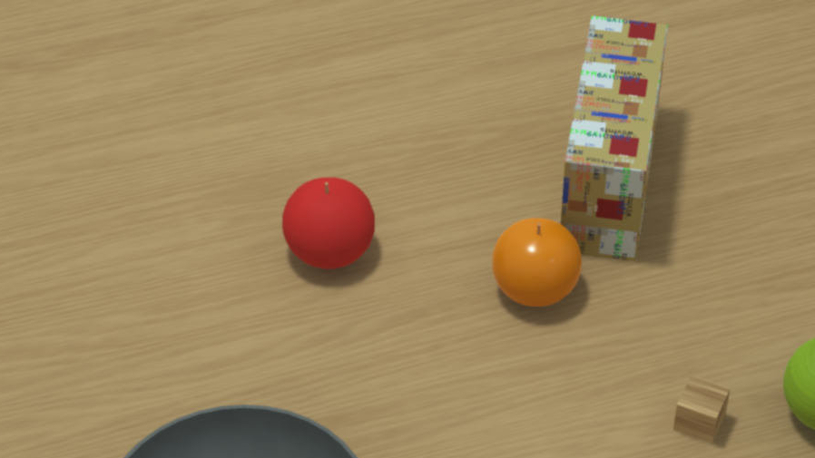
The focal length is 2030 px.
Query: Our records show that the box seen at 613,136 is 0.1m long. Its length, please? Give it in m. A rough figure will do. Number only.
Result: 0.1
